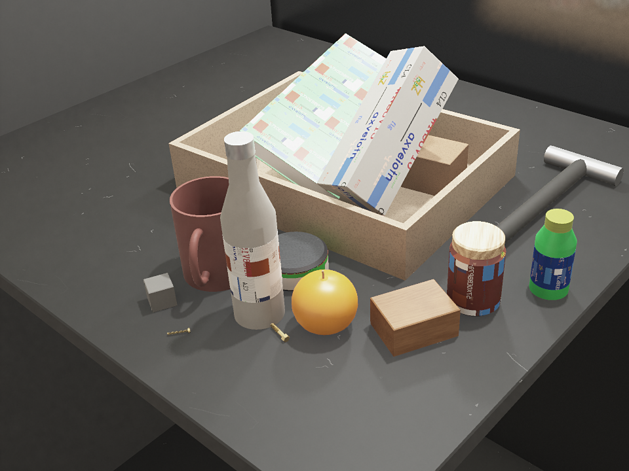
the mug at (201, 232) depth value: 0.9 meters
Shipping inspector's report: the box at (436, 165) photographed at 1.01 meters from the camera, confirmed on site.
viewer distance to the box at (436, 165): 1.01 meters
